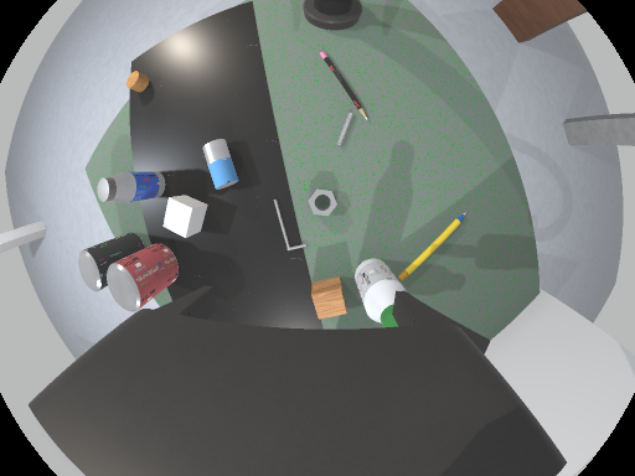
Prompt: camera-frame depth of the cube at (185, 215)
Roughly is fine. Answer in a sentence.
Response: Along the camera's viewing axis, the cube at (185, 215) is 0.25 m out.

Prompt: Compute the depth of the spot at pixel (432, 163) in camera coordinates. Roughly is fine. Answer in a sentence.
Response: The camera sees the spot at pixel (432, 163) at a depth of 0.27 m.

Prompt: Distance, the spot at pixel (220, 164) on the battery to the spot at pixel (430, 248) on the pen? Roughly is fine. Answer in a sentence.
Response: Going straight from the spot at pixel (220, 164) on the battery to the spot at pixel (430, 248) on the pen covers 0.31 m.

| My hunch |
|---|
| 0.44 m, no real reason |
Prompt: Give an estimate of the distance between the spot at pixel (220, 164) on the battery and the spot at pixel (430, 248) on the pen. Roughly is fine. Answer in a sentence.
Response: The distance from the spot at pixel (220, 164) on the battery to the spot at pixel (430, 248) on the pen is 0.31 m.

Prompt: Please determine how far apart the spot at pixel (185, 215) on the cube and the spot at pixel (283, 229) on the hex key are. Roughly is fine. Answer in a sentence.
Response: The vector from the spot at pixel (185, 215) on the cube to the spot at pixel (283, 229) on the hex key has a length of 0.14 m.

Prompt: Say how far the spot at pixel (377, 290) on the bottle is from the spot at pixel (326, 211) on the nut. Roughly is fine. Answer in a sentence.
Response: Taking depth into account, the spot at pixel (377, 290) on the bottle and the spot at pixel (326, 211) on the nut are 0.12 m apart.

